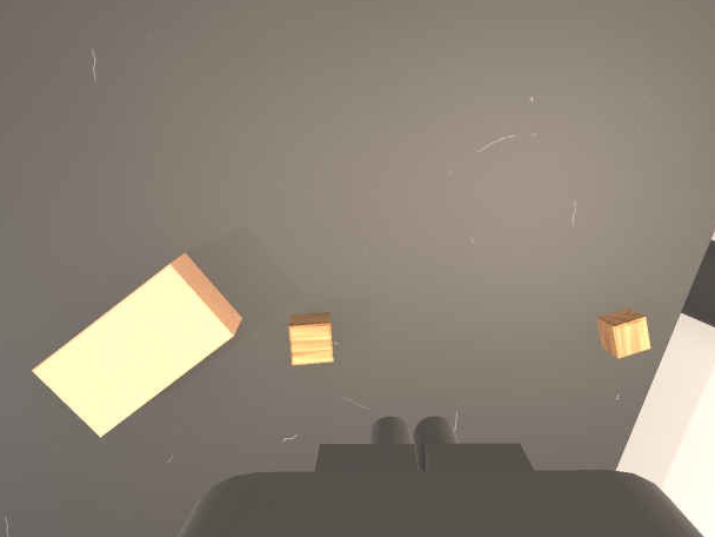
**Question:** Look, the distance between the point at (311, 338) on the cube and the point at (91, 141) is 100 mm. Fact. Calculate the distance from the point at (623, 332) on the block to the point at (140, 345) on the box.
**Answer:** 174 mm

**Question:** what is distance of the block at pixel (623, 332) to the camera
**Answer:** 197 mm

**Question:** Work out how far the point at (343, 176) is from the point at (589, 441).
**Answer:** 152 mm

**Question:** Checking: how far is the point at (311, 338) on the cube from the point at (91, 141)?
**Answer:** 100 mm

